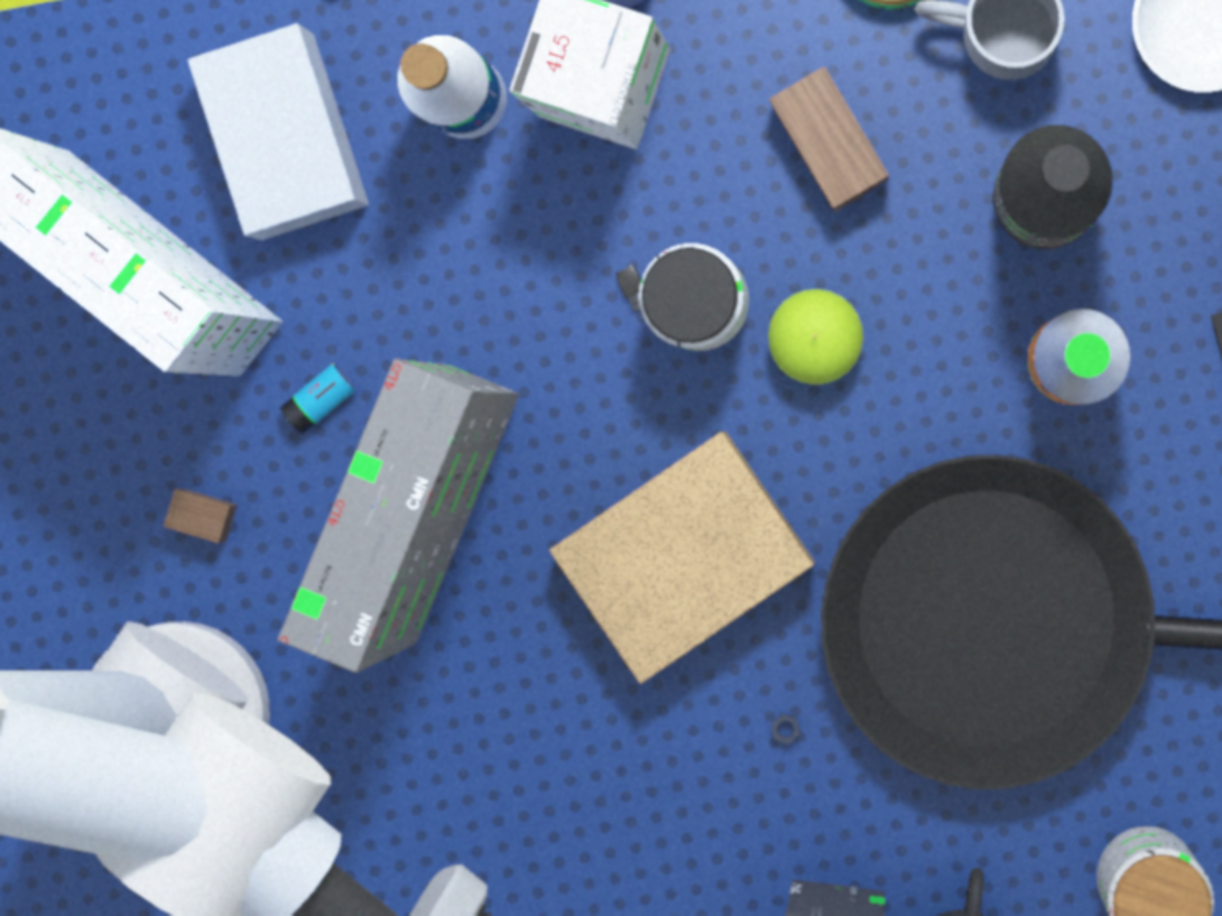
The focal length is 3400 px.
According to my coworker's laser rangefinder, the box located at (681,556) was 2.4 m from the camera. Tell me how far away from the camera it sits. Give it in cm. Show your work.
Depth = 240.0 cm (from the question)
So the depth is 240.0 cm.
